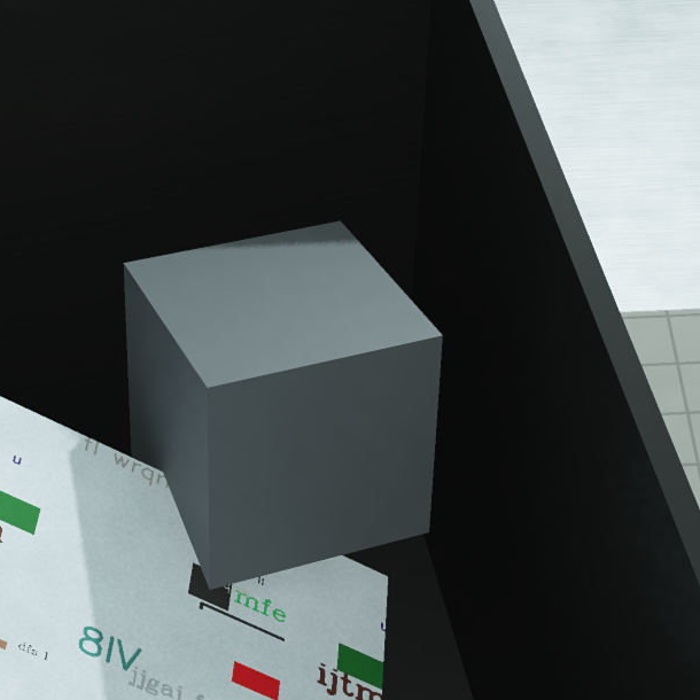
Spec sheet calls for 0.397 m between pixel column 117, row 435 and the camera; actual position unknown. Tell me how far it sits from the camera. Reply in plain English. Its depth is about 0.522 m.
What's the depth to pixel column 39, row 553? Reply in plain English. 0.343 m or so.
